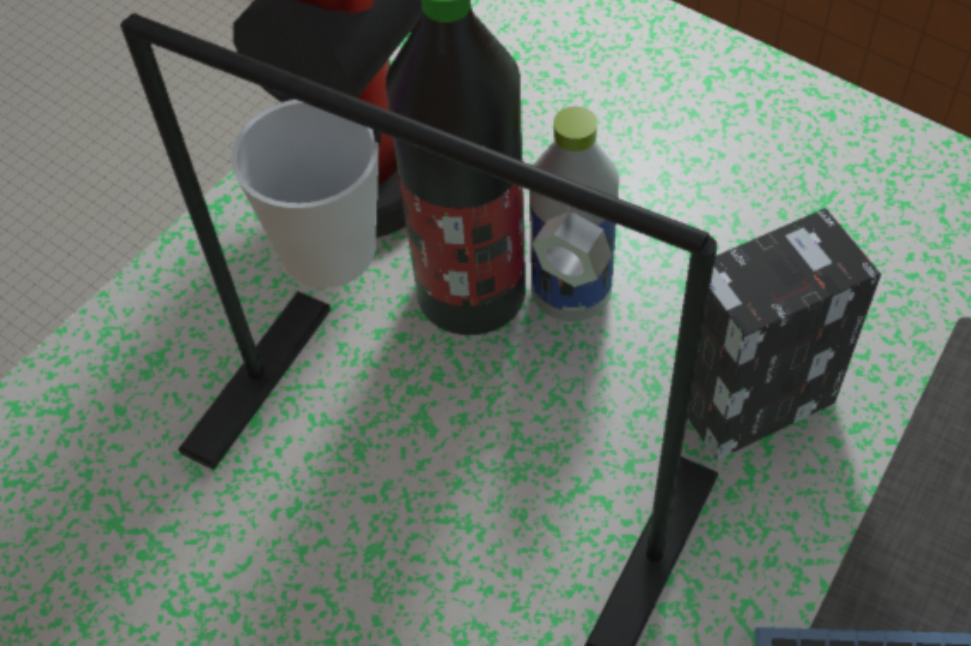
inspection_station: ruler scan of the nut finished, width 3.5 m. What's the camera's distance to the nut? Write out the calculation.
3.5 m can't be right, so I'll go by the picture.
True span ≈ 3.5 cm
Opposite edges: (542, 230), (603, 267)
Span in pixels = √((603 - 542)² + (267 - 230)²) = 71 px
Focal length ≈ 1280 px
Depth = focal length · true span / span in pixels = 1280 · 3.5 / 71 = 63.1 cm
